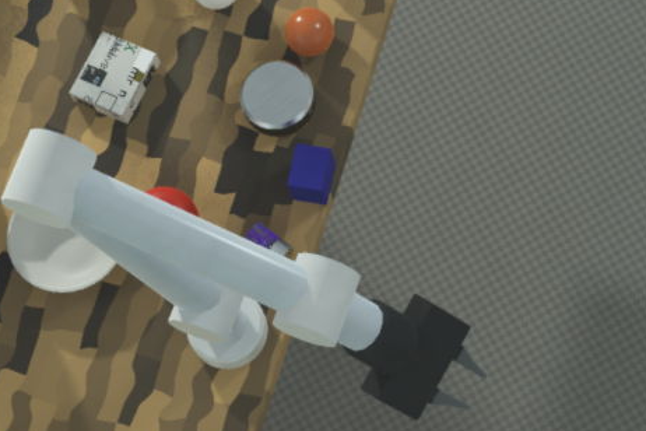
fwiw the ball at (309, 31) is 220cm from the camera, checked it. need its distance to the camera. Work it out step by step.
Distance from the camera = 220.0 cm, as given
No estimate is needed, so the answer is 220.0 cm.
